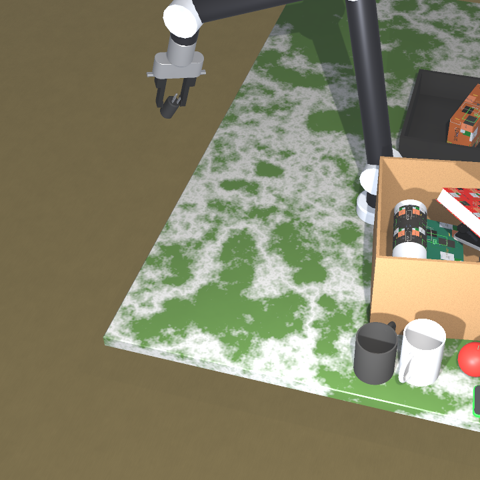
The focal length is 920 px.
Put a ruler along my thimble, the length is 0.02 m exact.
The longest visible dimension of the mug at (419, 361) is 0.13 m.
